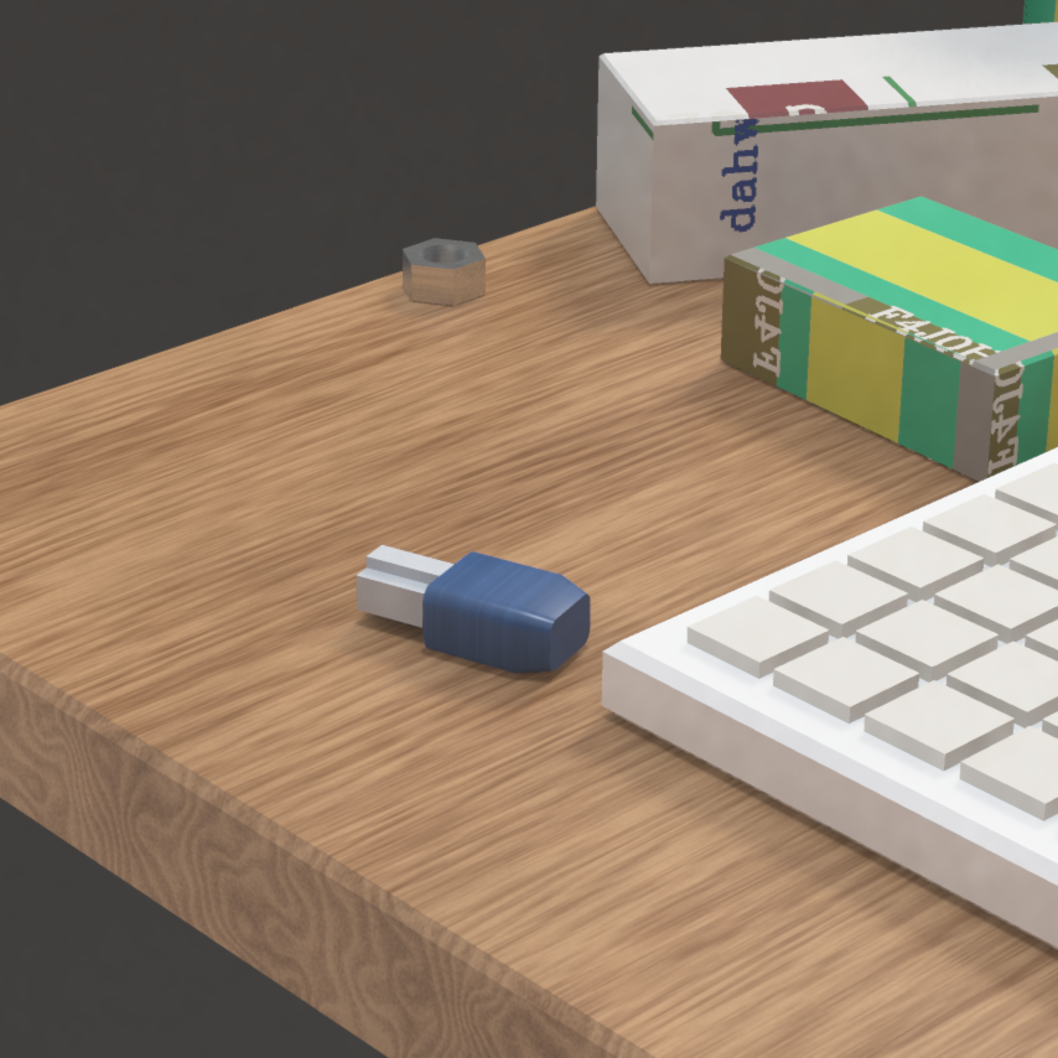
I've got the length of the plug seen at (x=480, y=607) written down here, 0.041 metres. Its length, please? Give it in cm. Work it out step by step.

Physical size = 4.1 cm (given)
No estimate is needed, so the answer is 4.1 cm.
